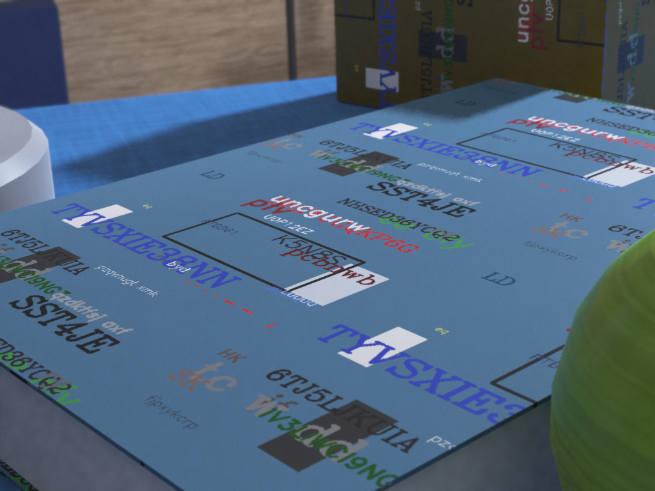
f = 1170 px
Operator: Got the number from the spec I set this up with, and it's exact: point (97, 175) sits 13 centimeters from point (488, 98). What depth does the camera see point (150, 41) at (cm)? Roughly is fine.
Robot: That's 288 centimeters.
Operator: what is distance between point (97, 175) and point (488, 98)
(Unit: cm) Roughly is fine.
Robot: That's given as 13 centimeters.
